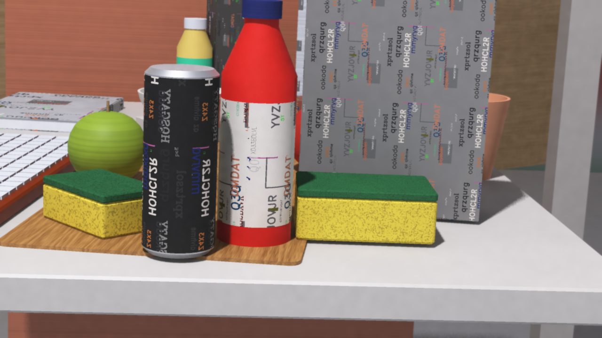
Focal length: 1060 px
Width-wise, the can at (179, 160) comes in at 5 cm.
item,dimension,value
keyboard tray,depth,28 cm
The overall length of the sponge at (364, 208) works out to 11 cm.
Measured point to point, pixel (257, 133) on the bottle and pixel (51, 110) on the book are 61 cm apart.
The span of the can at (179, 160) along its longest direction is 14 cm.
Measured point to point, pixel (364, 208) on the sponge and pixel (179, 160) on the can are 16 cm apart.
